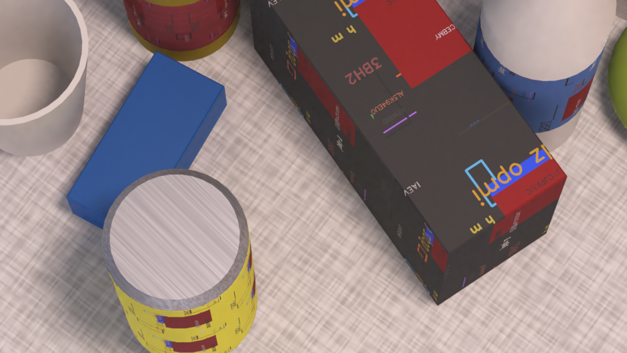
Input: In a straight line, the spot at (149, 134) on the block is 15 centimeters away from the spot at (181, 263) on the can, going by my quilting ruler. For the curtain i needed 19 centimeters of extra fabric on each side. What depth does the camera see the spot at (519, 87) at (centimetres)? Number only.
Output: 110
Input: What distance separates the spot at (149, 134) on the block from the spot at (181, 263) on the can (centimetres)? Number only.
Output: 15
